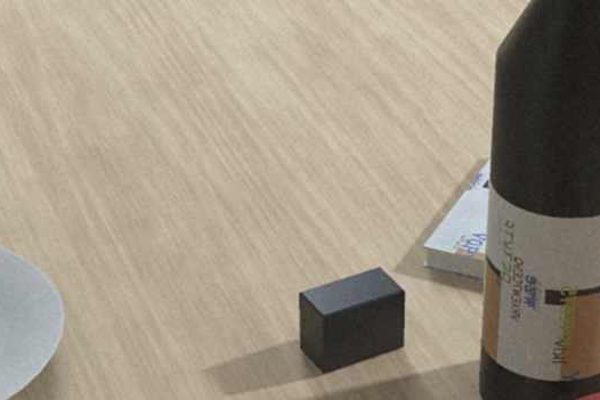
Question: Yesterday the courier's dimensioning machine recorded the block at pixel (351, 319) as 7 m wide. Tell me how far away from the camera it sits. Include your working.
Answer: 7 m can't be right, so I'll go by the picture.
Real span ~ 7.0 cm
Endpoints: (300, 337), (404, 302)
Apparent span = sqrt((404 - 300)**2 + (337 - 302)**2) = 110 px
Focal length ~ 1880 px
Distance from the camera = focal length * real span / apparent span = 1880 * 7.0 / 110 = 119.6 cm
